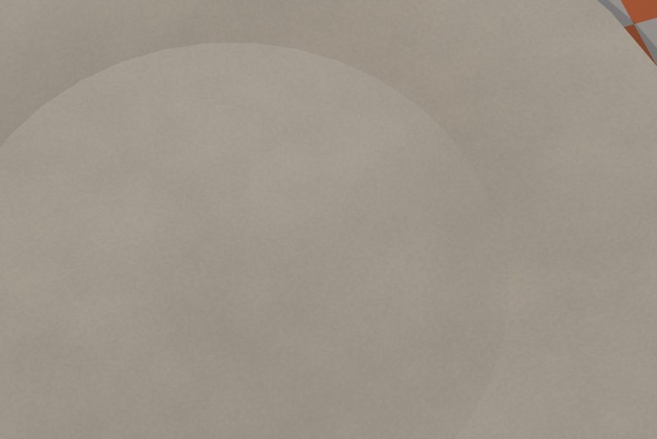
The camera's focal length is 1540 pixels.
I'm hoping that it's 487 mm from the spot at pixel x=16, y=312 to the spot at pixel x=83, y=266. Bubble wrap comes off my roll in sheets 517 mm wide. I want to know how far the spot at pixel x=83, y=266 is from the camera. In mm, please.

332 mm.

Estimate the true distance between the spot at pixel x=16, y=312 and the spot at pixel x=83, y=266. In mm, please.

17 mm.

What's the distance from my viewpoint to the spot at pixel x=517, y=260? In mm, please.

333 mm.

